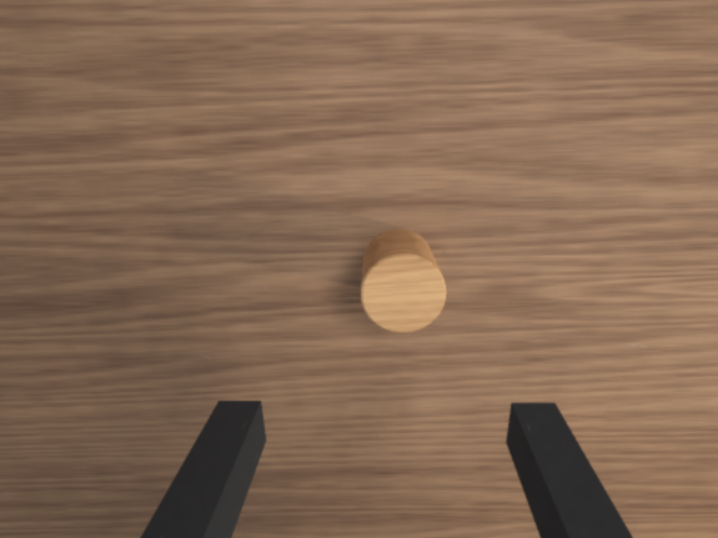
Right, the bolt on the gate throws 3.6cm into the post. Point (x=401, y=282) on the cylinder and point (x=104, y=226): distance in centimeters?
approximately 17.2cm
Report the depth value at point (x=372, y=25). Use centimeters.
approximately 20.6cm
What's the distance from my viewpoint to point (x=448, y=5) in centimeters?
approximately 20.2cm
